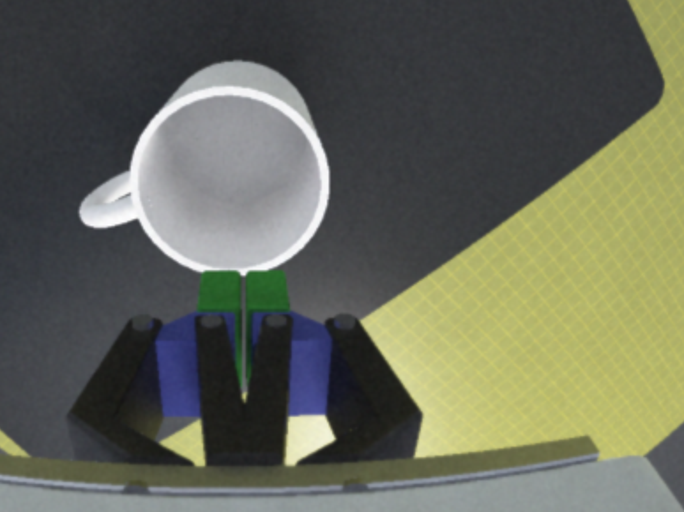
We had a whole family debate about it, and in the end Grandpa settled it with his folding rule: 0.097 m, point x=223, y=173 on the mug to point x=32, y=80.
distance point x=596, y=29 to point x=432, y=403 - 0.217 m
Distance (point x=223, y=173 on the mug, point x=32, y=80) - 0.097 m
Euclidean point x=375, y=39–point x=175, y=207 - 0.11 m
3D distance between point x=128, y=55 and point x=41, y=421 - 0.217 m
